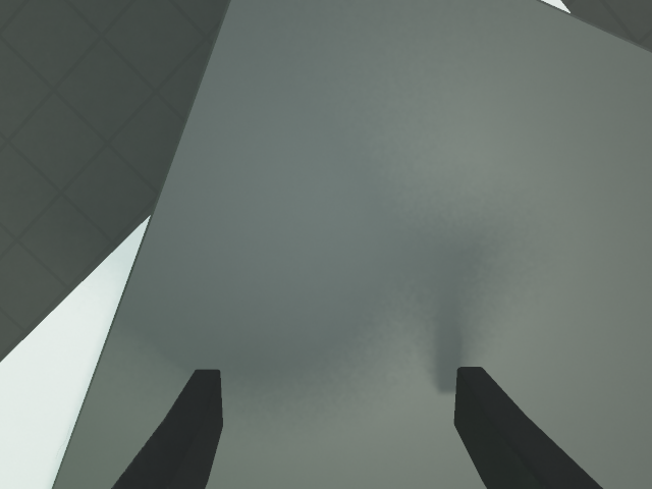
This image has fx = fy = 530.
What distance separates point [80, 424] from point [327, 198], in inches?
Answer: approx. 3.6 inches
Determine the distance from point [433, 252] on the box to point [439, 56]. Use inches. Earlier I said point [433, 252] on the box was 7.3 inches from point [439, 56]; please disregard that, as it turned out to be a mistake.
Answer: approx. 1.8 inches
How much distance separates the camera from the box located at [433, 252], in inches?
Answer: approx. 5.2 inches
